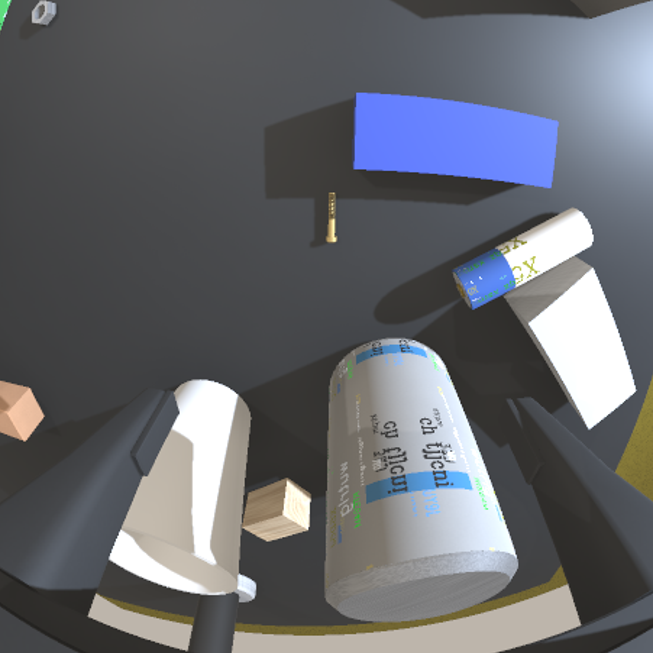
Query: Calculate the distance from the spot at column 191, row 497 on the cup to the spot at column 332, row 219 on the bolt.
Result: 13.2 cm
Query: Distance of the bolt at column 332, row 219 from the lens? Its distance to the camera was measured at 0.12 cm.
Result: Roughly 14.9 cm. The 0.12 cm figure must have the wrong number or unit.
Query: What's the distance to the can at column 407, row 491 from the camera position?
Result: 10 cm
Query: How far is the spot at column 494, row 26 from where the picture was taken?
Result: 10.3 cm
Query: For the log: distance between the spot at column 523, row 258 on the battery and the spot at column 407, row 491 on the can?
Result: 10.8 cm
